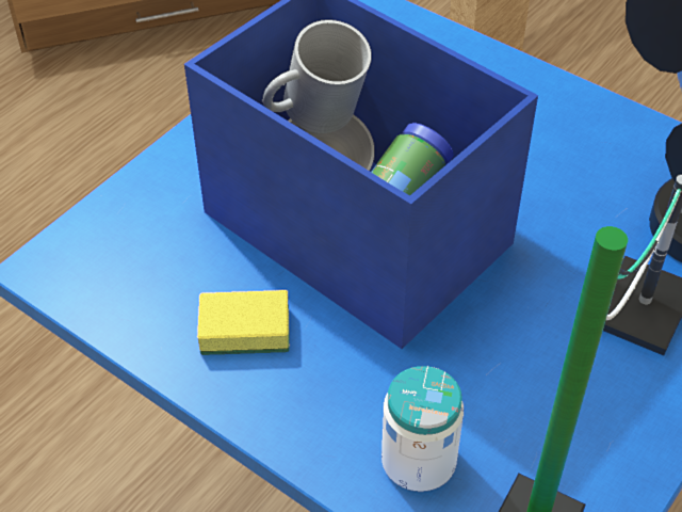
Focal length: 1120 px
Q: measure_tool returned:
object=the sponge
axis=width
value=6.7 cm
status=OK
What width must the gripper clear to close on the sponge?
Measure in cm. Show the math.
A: Real size = 6.7 cm (as stated)
There's nothing to calculate: the width is 6.7 cm.
